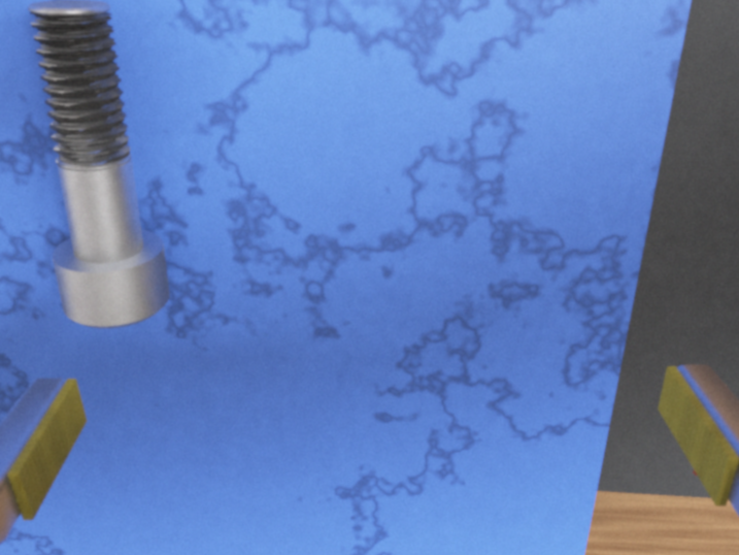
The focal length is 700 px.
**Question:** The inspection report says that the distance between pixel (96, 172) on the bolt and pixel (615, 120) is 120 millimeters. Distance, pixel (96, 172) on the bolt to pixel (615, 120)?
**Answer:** 120 millimeters.

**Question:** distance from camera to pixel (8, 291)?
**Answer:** 192 millimeters.

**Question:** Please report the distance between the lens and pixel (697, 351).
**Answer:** 195 millimeters.

